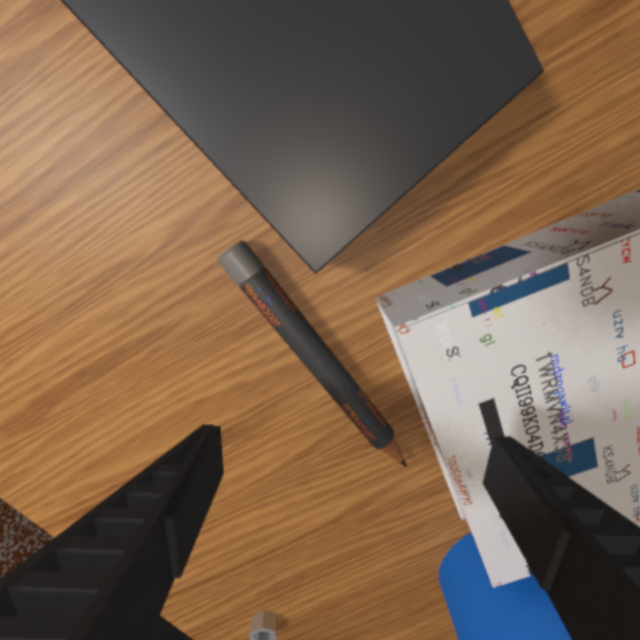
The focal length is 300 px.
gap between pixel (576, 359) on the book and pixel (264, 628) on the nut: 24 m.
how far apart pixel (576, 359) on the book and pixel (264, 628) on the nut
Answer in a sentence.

24 m can't be right. It looks like about 23.5cm.

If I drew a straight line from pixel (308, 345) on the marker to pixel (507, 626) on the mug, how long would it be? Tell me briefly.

~16.6cm

